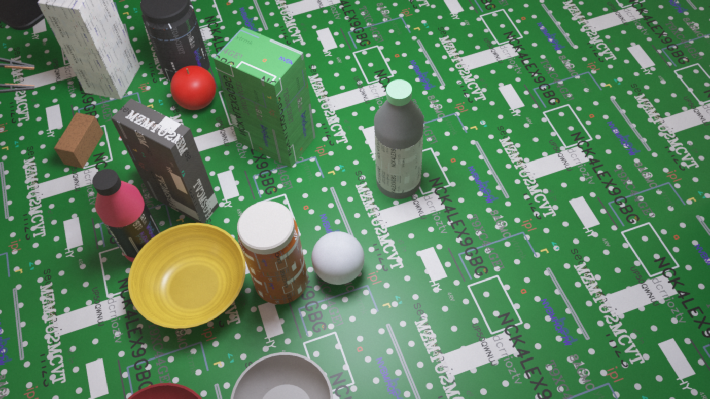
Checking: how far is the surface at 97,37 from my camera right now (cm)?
104 centimeters
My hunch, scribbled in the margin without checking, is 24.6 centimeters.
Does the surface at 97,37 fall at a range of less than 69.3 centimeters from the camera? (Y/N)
N
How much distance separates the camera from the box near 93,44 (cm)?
103.7 centimeters
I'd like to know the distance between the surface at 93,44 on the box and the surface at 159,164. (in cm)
24.6 centimeters
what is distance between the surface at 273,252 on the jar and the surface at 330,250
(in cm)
9.7 centimeters
